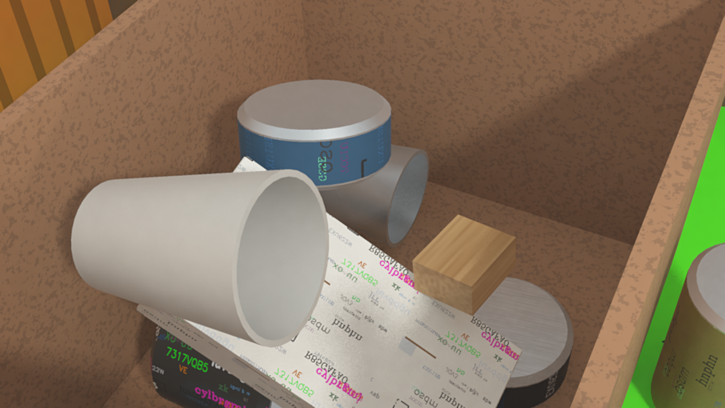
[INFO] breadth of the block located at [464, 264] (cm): 4.4
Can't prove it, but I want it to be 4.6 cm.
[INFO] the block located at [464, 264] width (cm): 4.4
